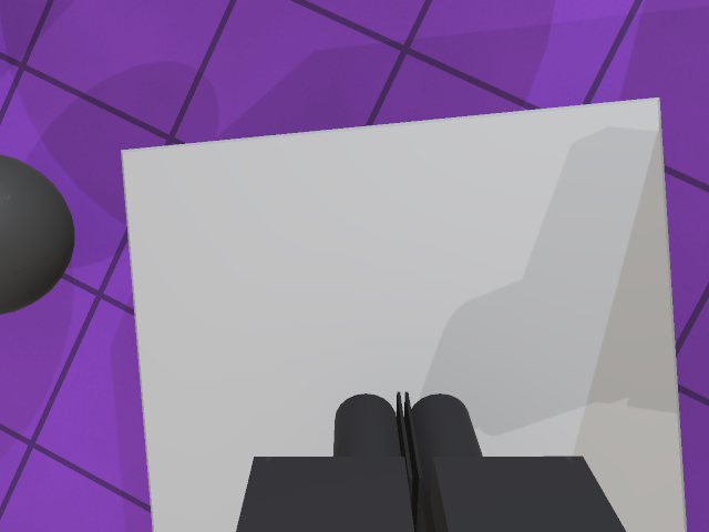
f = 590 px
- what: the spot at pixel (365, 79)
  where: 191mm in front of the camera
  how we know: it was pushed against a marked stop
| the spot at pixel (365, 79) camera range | 191mm |
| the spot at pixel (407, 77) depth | 190mm |
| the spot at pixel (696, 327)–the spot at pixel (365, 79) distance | 130mm |
